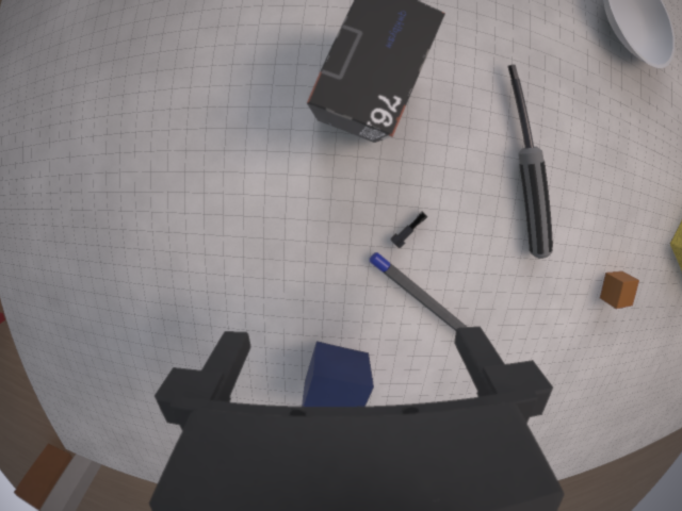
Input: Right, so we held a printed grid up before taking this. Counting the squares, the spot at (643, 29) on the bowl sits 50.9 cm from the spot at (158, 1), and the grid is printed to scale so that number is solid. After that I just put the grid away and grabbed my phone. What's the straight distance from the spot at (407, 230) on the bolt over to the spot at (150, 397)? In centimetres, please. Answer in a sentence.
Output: A straight line from the spot at (407, 230) on the bolt to the spot at (150, 397) would be 35.1 cm long.
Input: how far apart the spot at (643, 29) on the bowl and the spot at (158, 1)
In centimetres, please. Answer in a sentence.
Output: A straight line from the spot at (643, 29) on the bowl to the spot at (158, 1) would be 50.9 cm long.
